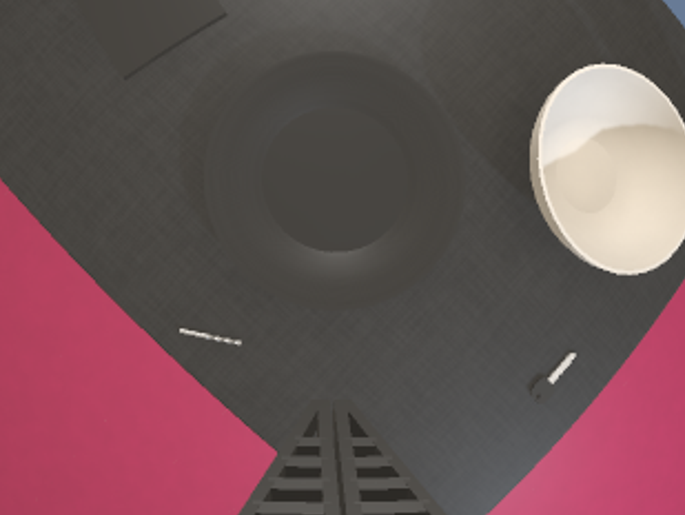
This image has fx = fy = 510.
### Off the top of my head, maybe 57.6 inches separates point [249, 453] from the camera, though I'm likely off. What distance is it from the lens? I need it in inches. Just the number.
48.1

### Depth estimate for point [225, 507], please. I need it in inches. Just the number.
48

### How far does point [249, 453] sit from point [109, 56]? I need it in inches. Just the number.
43.2

